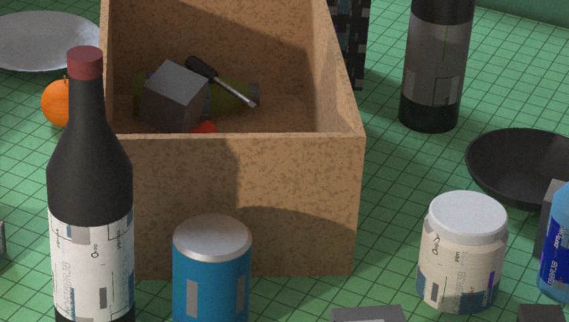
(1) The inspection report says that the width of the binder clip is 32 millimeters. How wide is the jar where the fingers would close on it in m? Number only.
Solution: 0.081
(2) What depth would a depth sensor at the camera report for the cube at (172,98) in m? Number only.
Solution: 1.397
